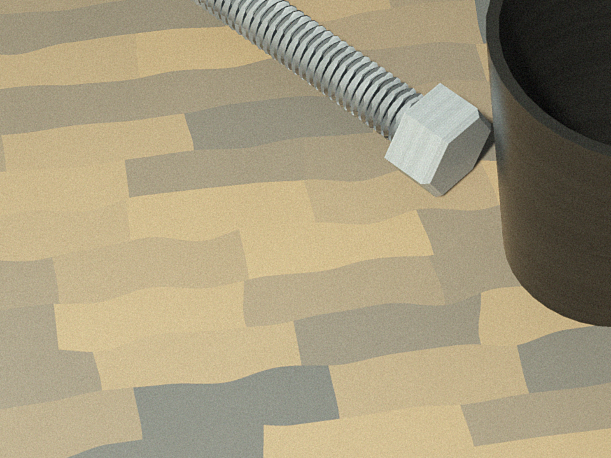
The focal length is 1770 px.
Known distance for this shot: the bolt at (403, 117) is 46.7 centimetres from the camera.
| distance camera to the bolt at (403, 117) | 46.7 centimetres. |
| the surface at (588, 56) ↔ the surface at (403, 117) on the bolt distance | 5.1 centimetres. |
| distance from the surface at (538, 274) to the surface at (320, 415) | 6.6 centimetres. |
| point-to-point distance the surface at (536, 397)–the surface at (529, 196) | 5.4 centimetres. |
